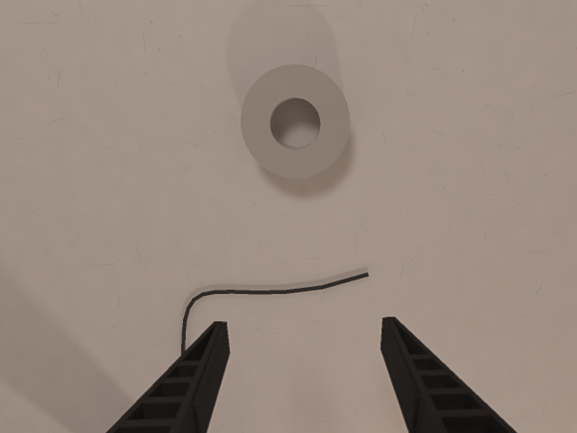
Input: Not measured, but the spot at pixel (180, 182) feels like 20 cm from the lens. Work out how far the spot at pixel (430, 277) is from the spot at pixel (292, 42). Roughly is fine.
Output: roughly 20 cm
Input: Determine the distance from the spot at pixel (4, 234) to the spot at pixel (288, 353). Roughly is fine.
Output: roughly 25 cm
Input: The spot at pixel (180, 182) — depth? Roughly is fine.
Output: roughly 24 cm
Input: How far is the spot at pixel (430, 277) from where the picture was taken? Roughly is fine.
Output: roughly 25 cm
